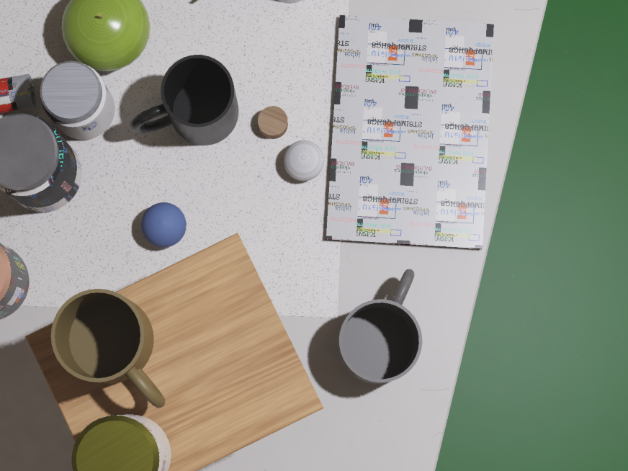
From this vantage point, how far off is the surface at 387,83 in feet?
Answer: 5.3 feet.
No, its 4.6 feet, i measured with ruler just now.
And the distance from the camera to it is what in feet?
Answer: 4.6 feet.
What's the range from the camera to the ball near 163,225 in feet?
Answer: 4.5 feet.
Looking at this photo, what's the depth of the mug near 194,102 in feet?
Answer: 4.6 feet.
